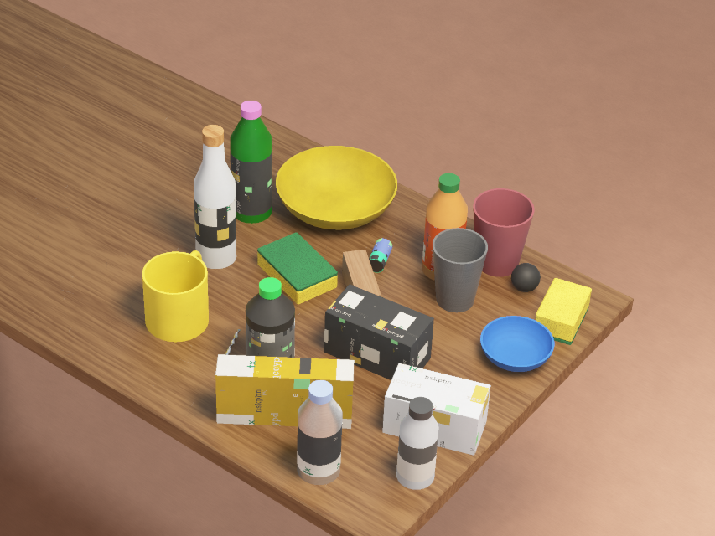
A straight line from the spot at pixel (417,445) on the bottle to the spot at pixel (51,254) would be 0.7 m long.
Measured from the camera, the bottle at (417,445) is 2.23 m away.
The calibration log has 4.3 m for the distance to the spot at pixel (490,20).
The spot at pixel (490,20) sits 4.3 m from the camera.
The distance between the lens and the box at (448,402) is 2.3 m.
